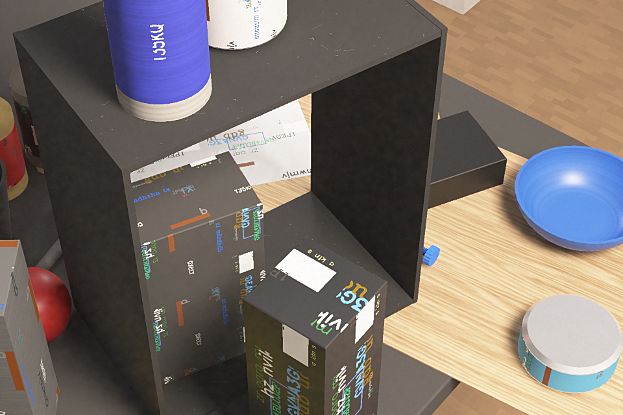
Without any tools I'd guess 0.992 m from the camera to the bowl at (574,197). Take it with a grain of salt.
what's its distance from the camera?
The depth is 1.144 m.
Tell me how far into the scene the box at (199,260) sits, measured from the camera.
The depth is 0.902 m.
